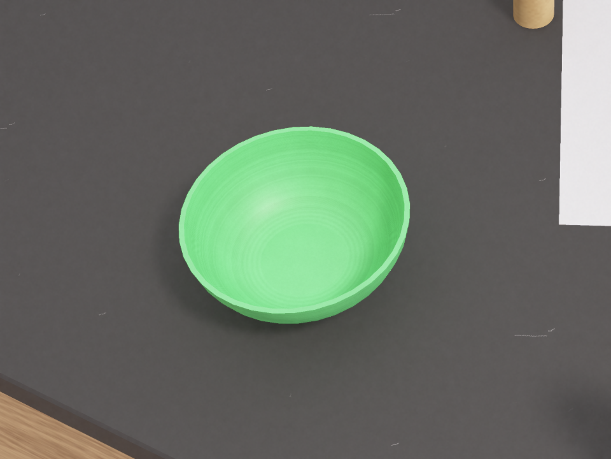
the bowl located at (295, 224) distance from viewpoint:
73.5 centimetres
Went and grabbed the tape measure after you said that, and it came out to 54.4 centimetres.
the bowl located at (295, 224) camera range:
54.4 centimetres
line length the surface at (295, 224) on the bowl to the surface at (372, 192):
3.8 centimetres
